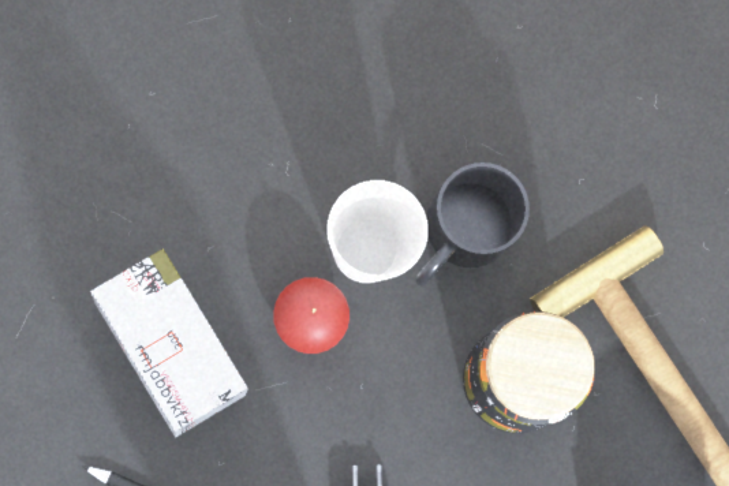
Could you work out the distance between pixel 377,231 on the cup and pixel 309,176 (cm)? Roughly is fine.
7 centimeters

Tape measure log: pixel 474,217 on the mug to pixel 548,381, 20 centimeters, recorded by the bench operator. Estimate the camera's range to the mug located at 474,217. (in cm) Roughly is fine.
186 centimeters

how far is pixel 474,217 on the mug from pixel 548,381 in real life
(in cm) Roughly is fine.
20 centimeters

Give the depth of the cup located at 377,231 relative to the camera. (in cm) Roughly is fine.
185 centimeters

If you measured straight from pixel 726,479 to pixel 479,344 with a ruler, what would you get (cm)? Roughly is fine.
23 centimeters

